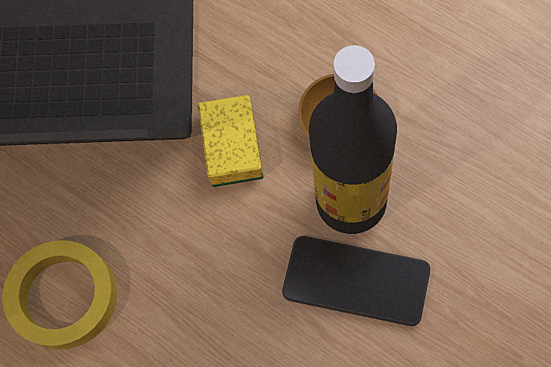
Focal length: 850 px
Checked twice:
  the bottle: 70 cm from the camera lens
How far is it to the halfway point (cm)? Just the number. 35
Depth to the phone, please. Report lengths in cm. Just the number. 87.8
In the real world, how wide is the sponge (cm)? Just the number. 5.7
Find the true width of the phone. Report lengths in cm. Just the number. 7
